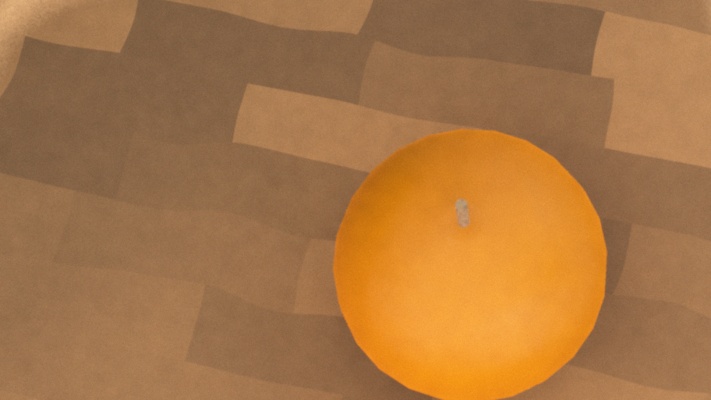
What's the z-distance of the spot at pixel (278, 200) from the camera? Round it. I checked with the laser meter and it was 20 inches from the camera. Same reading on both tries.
20 inches.
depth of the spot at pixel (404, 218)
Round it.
18 inches.
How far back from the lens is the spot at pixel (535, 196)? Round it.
18 inches.
